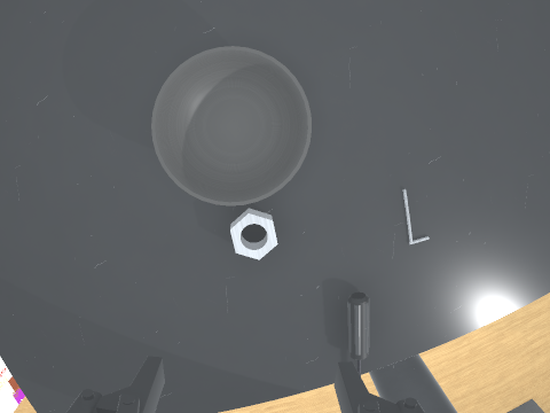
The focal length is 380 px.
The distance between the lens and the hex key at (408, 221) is 359 millimetres.
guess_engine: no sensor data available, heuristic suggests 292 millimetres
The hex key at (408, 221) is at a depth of 359 millimetres.
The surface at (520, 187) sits 363 millimetres from the camera.
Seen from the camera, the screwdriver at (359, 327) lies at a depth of 360 millimetres.
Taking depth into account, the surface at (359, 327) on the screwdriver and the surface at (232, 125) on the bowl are 230 millimetres apart.
